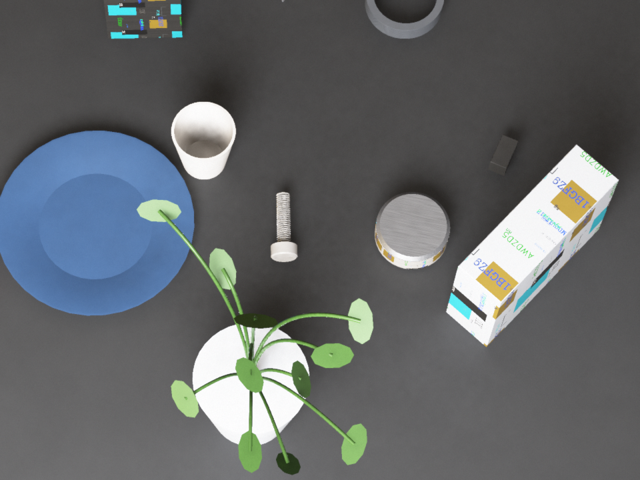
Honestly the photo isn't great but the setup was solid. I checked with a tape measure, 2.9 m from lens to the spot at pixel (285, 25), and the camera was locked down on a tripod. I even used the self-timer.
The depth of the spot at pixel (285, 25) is 2.9 m.
